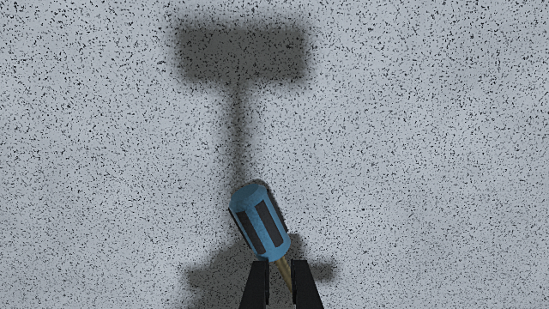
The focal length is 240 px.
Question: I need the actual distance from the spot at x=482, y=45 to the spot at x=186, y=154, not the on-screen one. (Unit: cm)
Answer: Approximately 17 cm.

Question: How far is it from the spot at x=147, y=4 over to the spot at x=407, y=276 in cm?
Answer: Approximately 22.9 cm.

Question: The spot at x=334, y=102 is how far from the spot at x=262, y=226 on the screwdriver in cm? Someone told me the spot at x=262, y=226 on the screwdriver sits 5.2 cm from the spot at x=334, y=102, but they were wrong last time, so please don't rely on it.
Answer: Approximately 7.8 cm.

